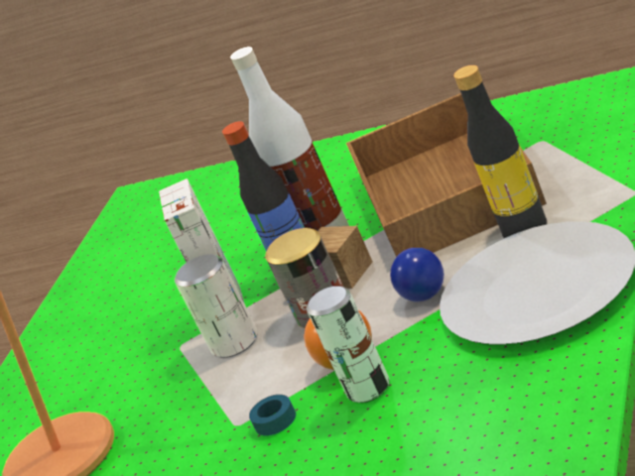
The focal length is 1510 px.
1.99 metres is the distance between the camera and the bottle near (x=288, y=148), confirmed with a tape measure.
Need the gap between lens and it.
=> The camera is separated from the bottle near (x=288, y=148) by 1.99 metres.
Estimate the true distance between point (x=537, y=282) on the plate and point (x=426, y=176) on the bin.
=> Point (x=537, y=282) on the plate and point (x=426, y=176) on the bin are 0.38 metres apart.
